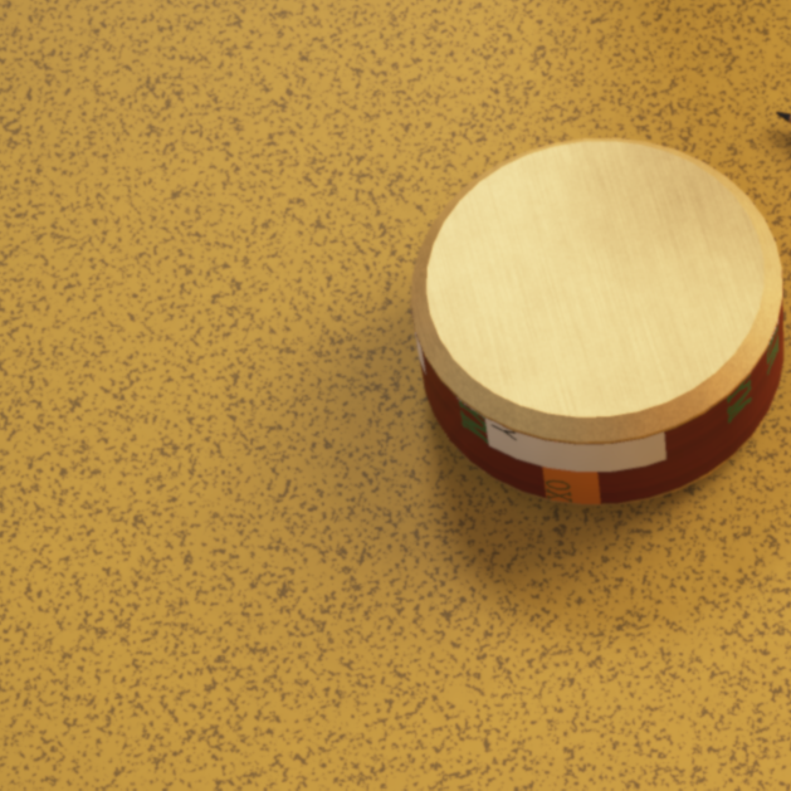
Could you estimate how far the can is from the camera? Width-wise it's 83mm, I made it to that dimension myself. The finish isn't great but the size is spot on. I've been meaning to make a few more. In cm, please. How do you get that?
Physical size = 8.3 cm (from the question)
Opposite edges: (414, 326), (783, 317)
Size in pixels = sqrt((783 - 414)^2 + (326 - 317)^2) = 369 px
Focal length ≈ 3770 px
Distance = focal length * physical size / size in pixels = 3770 * 8.3 / 369 = 84.8 cm
